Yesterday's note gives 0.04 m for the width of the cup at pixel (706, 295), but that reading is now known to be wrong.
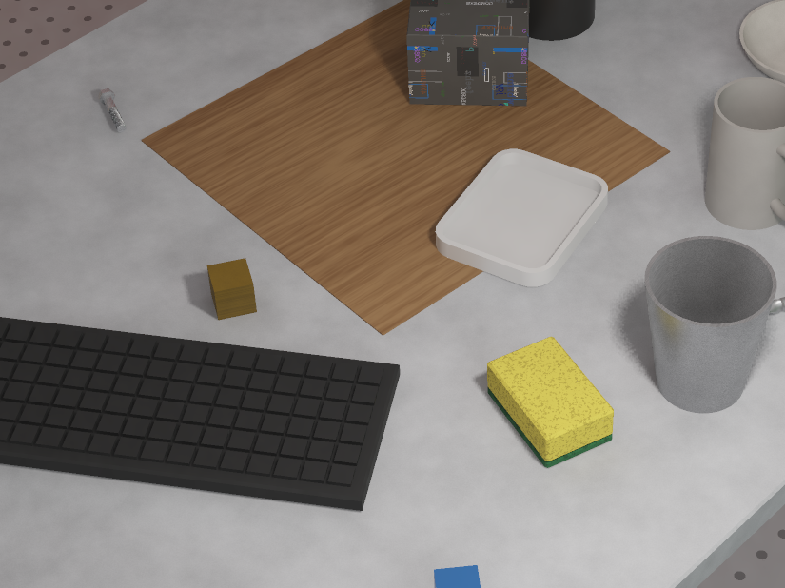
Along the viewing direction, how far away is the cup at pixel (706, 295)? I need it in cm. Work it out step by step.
Real size: about 8.2 cm
Edges: (648, 304), (759, 341)
Size in pixels = sqrt((759 - 648)^2 + (341 - 304)^2) = 117 px
Focal length: about 1920 px
Distance = focal length * real size / size in pixels = 1920 * 8.2 / 117 = 134.6 cm
